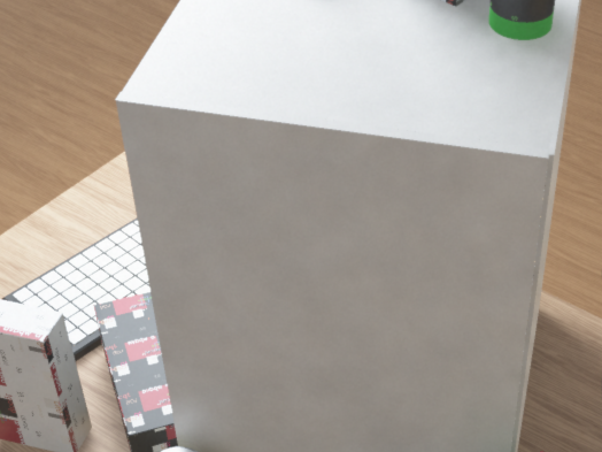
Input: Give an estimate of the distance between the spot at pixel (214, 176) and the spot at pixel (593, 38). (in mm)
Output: 2306 mm.
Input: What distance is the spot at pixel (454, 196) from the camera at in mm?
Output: 802 mm.
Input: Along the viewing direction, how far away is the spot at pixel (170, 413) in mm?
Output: 1156 mm.
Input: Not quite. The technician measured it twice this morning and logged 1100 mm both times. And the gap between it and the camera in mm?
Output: 1100 mm.
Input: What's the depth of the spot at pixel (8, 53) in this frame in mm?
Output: 2830 mm.
